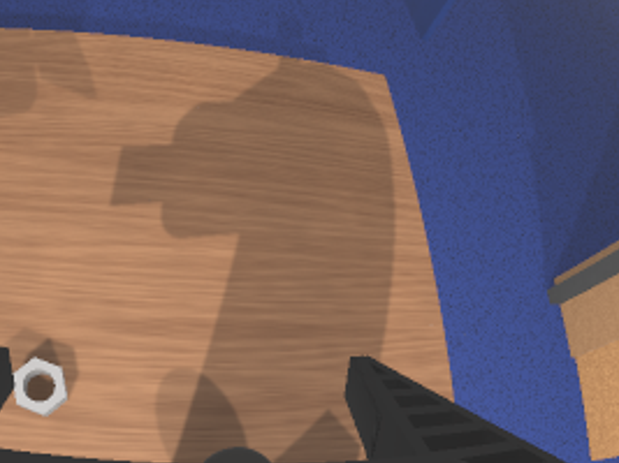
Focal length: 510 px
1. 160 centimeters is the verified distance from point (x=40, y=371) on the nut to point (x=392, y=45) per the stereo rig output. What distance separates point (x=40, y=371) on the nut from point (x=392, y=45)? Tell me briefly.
160 centimeters
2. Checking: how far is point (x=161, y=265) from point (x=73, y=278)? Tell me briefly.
It comes to 4 centimeters.
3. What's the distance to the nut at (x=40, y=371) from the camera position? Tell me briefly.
It's 17.4 centimeters away.
